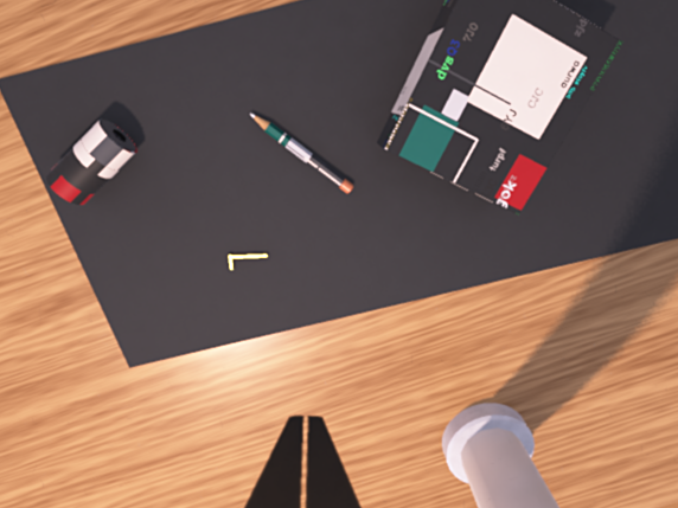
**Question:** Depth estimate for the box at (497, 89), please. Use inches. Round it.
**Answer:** 13 inches

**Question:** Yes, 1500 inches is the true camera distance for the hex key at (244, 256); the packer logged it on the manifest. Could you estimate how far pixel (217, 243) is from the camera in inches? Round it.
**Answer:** 16 inches

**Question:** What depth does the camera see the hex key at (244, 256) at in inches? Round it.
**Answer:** 1500 inches can't be right. It looks like about 16 inches.

